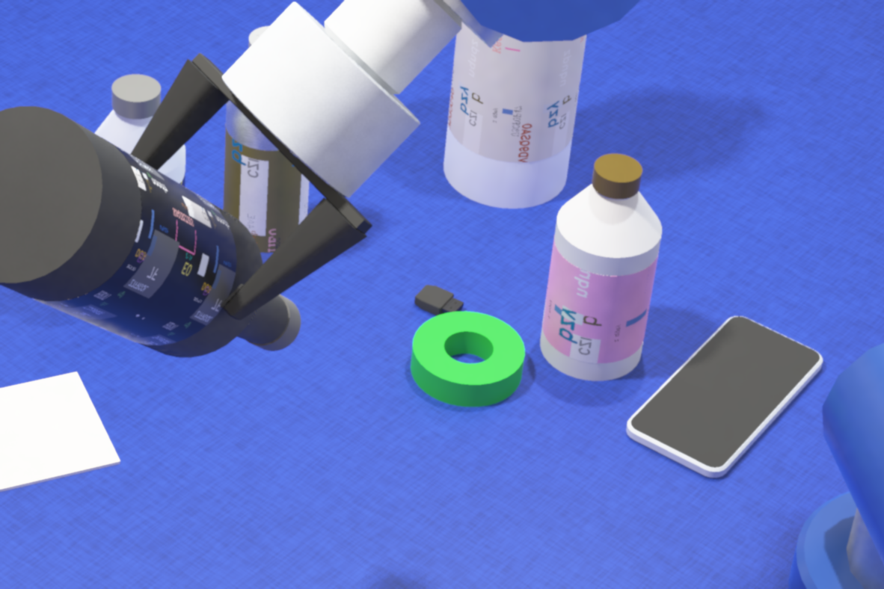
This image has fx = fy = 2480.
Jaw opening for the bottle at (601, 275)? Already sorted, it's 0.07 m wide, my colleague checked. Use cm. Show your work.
Actual size ≈ 7.0 cm (given)
So the width is 7.0 cm.
